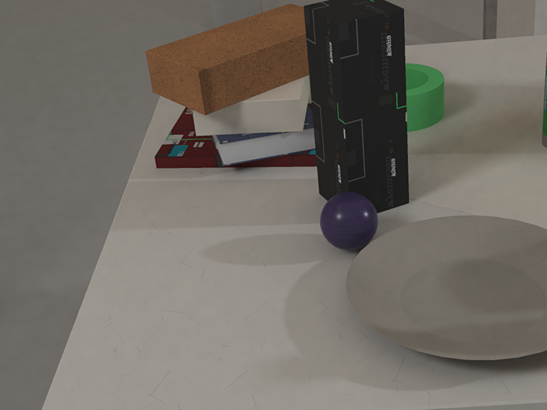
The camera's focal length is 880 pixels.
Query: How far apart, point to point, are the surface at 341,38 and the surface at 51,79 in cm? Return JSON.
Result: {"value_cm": 320.2}
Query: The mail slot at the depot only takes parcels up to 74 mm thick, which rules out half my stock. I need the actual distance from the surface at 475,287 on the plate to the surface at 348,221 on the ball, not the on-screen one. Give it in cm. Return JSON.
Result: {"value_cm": 13.3}
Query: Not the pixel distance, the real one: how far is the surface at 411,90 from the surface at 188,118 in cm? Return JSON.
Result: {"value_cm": 29.2}
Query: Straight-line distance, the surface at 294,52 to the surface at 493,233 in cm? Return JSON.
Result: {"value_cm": 33.7}
